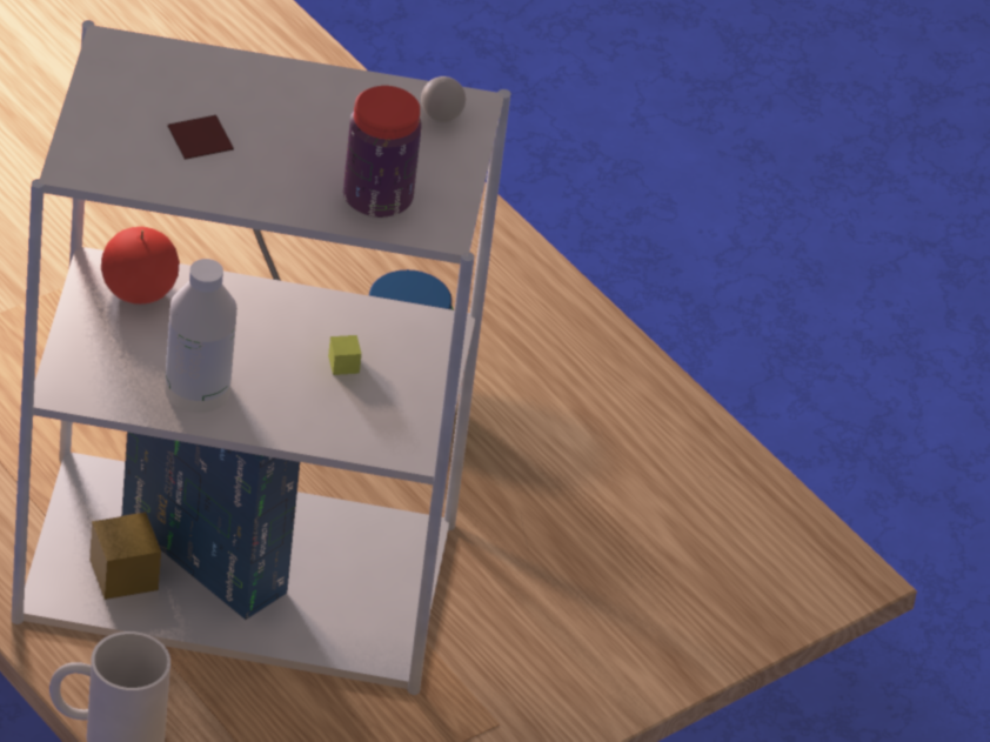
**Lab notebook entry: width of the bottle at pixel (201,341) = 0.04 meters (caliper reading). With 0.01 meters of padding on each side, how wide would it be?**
0.06 meters

